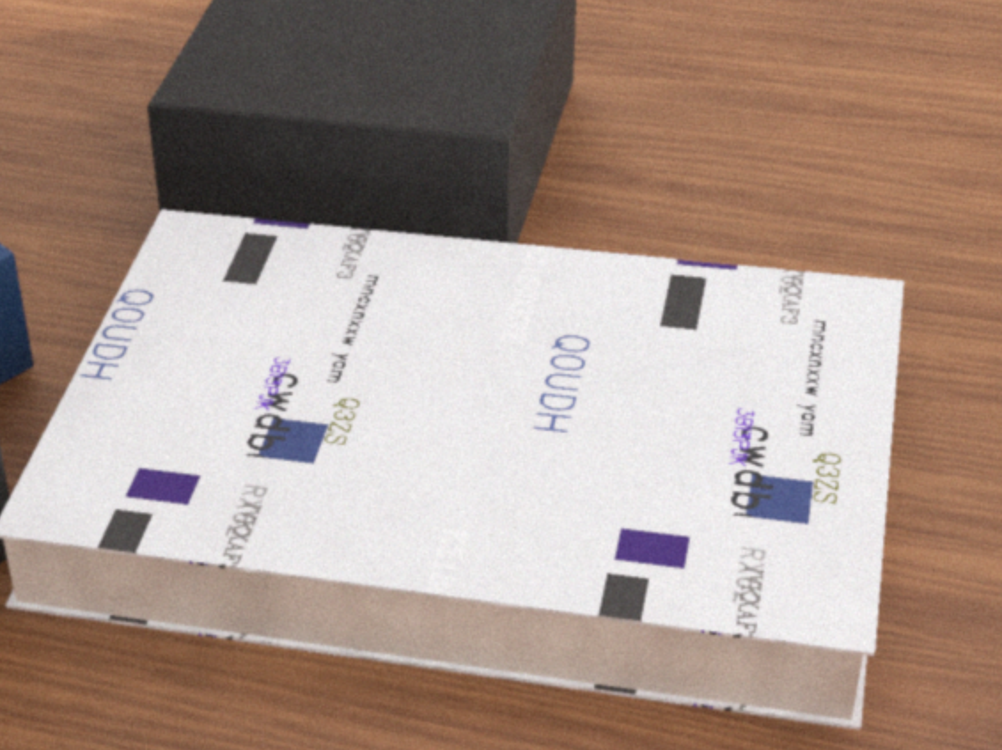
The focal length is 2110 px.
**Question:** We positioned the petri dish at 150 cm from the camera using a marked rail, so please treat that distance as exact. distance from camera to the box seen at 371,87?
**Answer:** 58 cm

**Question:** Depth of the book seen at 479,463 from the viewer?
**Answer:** 49.2 cm

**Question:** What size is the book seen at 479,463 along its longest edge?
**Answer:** 19.7 cm

